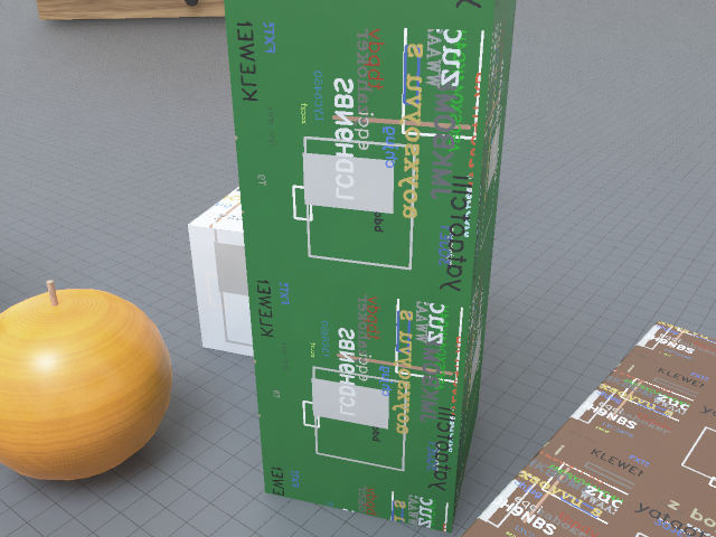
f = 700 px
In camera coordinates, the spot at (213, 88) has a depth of 36.5 inches.
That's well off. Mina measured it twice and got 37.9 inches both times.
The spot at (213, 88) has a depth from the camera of 37.9 inches.
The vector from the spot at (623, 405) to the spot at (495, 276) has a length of 8.8 inches.
